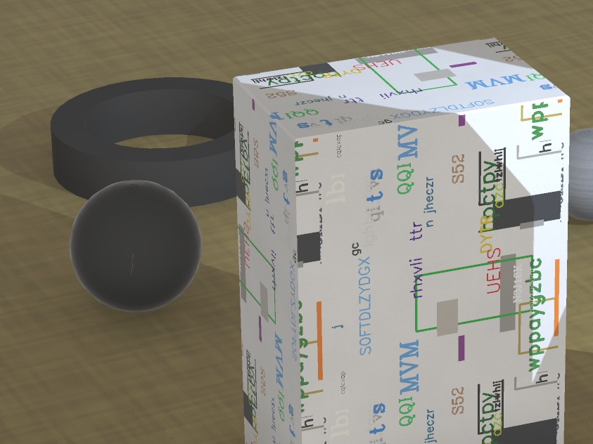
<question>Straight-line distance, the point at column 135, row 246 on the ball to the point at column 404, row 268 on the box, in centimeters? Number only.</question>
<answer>19.9</answer>
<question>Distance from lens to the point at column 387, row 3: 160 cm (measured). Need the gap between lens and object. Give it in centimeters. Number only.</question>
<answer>160</answer>
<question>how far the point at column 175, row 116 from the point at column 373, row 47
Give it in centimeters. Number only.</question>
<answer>15.5</answer>
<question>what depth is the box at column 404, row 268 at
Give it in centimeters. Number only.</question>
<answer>104</answer>
